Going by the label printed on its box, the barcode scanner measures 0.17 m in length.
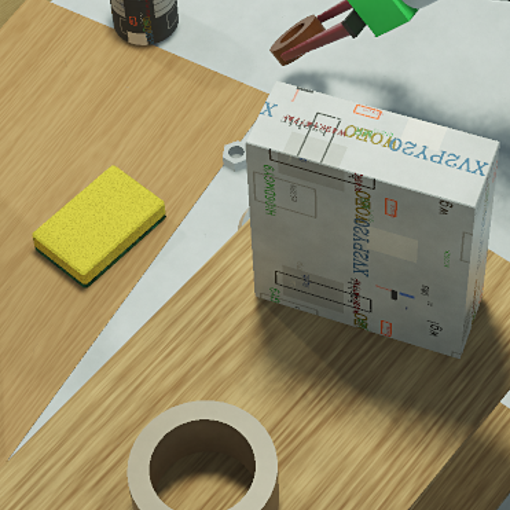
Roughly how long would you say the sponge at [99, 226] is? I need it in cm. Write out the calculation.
Distance from the camera ~ 167.1 cm
Edges: (55, 264), (142, 187)
Apparent size = sqrt((142 - 55)**2 + (264 - 187)**2) = 116 px
Focal length ~ 1730 px
Real size = distance from the camera * apparent size / focal length = 167.1 * 116 / 1730 = 11.2 cm
